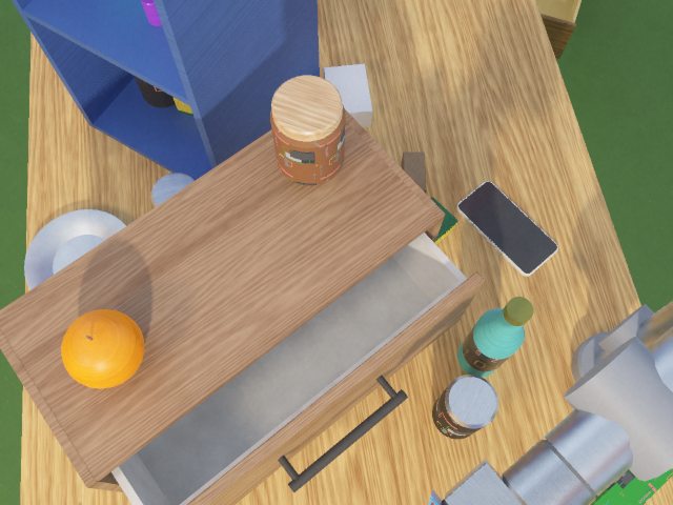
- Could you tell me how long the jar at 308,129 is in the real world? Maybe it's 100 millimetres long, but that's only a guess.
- close to 111 millimetres
